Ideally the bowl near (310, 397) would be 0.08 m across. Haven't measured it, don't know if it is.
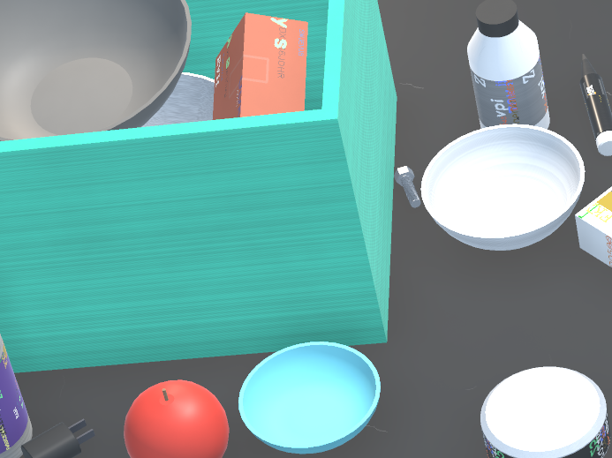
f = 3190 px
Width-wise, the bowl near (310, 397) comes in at 0.1 m.
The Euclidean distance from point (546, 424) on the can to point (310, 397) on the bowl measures 0.19 m.
